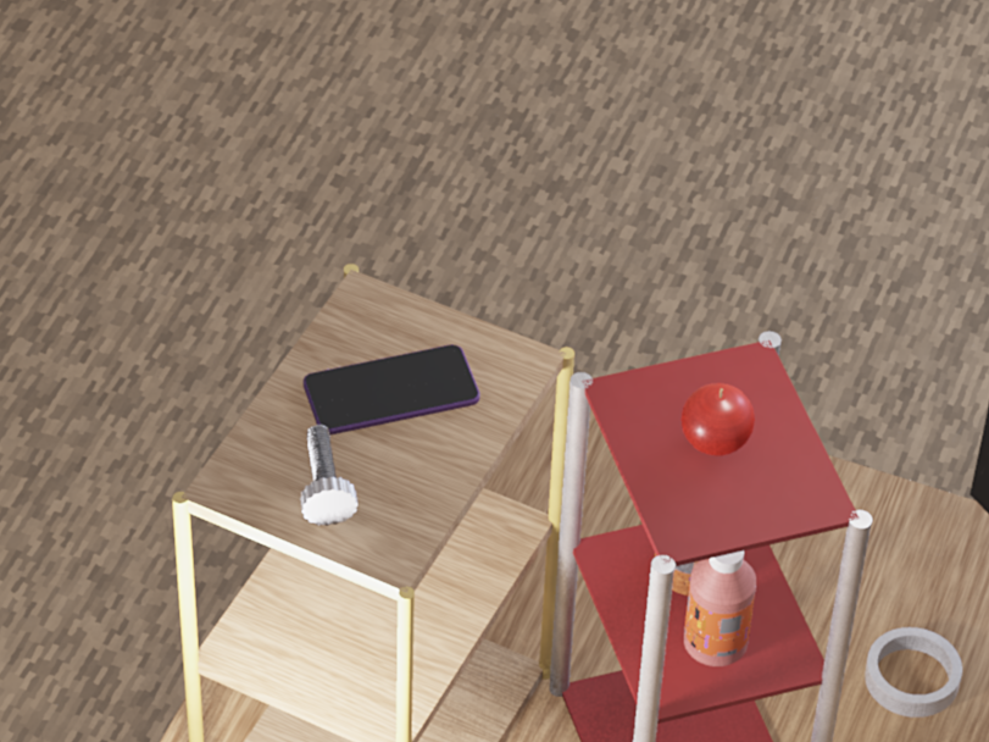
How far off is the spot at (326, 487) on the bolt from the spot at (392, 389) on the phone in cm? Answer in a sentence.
Taking depth into account, the spot at (392, 389) on the phone and the spot at (326, 487) on the bolt are 16 centimeters apart.
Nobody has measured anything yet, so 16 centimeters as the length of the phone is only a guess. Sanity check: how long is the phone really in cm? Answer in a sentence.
Along its longest axis, the phone measures 15 centimeters.
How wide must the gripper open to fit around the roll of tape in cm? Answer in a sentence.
The width across the roll of tape works out to 10 centimeters.
